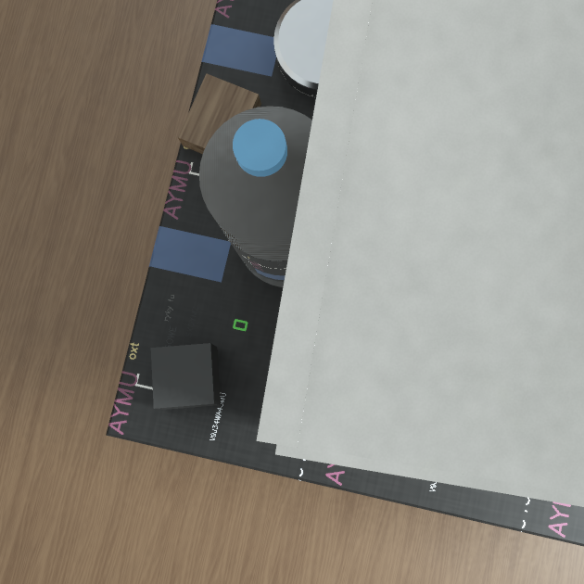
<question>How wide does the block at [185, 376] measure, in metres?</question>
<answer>approx. 0.05 m</answer>
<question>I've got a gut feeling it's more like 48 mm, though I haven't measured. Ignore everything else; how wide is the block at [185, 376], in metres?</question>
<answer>approx. 0.05 m</answer>
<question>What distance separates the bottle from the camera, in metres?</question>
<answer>approx. 0.699 m</answer>
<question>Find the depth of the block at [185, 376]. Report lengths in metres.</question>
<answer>approx. 0.913 m</answer>
